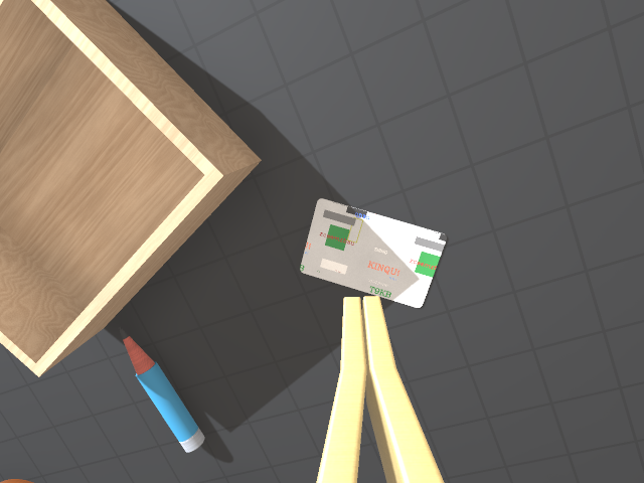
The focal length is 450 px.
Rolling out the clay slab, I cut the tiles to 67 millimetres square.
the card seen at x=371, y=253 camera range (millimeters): 294
